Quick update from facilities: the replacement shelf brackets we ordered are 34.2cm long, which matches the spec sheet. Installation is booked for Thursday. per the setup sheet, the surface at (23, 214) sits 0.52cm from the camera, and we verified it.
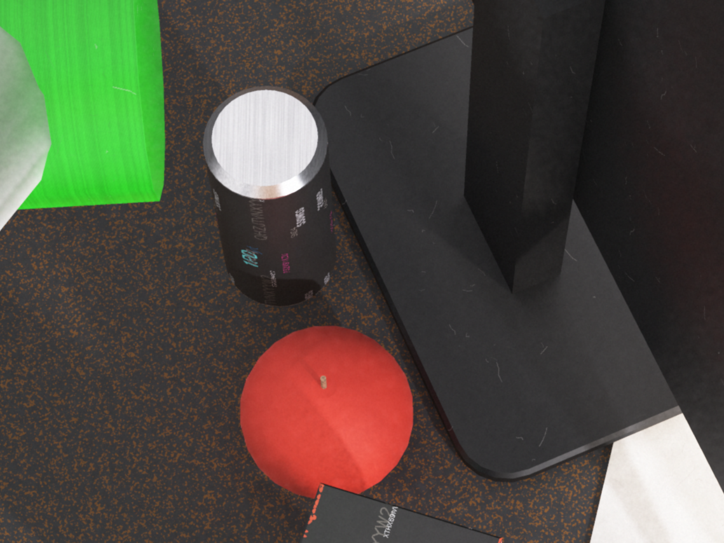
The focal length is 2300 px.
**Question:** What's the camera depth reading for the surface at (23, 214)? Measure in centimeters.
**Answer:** About 110.8cm, going by the photo. Is 0.52cm a typo?

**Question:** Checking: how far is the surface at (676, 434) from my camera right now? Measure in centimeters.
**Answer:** About 105.7cm

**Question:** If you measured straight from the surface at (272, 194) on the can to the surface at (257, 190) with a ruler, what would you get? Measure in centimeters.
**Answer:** About 0.7cm

